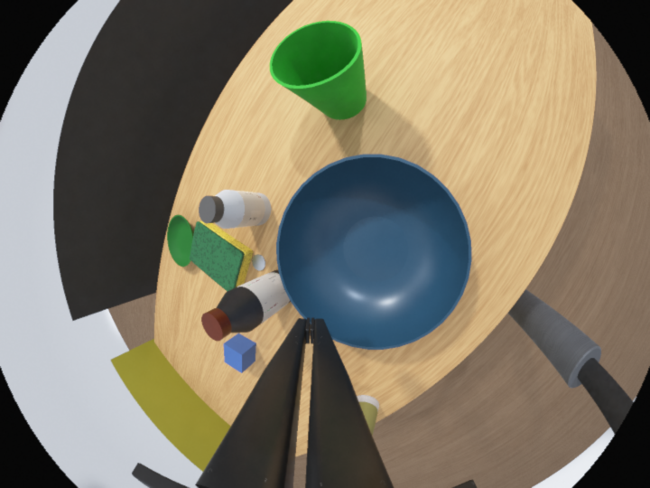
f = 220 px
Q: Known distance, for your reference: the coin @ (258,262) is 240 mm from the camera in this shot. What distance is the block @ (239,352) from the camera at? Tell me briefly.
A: 236 mm.
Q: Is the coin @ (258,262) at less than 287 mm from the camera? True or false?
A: true
